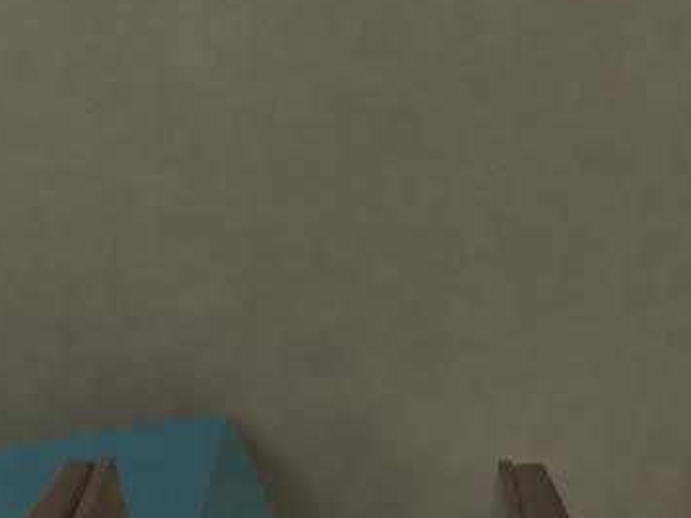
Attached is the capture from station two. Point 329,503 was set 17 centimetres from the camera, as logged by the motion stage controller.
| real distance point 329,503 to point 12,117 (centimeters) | 10 |
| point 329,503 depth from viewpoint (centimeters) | 17 |
